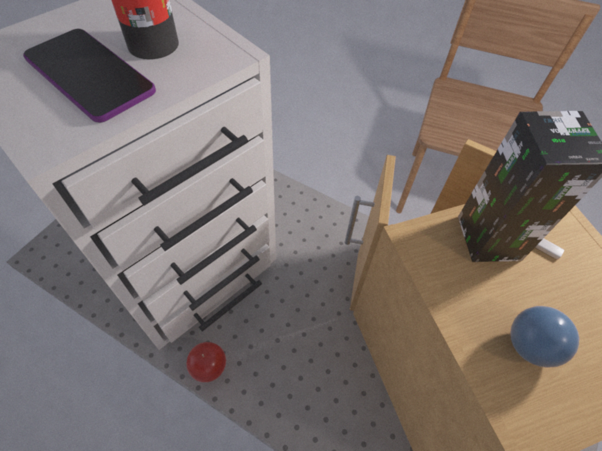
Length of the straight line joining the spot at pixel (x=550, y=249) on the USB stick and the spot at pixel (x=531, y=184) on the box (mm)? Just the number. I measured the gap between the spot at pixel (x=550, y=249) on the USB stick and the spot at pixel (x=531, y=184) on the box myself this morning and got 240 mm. 240
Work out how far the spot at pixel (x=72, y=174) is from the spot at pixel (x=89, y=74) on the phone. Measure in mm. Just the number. 157
